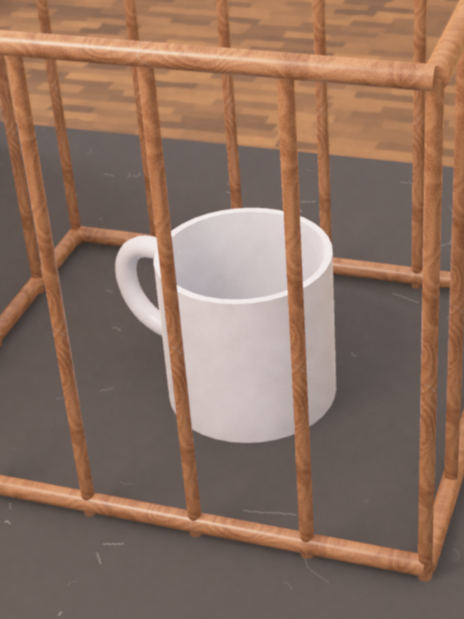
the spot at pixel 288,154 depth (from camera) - 449 millimetres
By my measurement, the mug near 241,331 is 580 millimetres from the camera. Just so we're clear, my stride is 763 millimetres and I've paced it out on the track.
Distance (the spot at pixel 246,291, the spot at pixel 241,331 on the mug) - 81 millimetres
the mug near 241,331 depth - 580 millimetres
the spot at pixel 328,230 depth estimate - 706 millimetres
